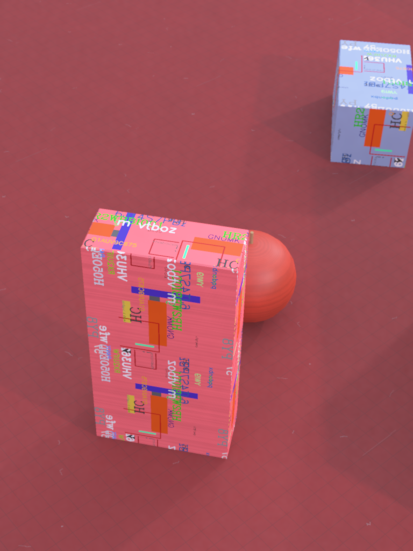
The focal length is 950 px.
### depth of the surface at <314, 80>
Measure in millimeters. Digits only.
1014

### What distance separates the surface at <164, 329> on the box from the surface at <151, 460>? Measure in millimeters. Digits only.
115

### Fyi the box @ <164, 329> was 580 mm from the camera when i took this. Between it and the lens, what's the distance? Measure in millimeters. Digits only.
580

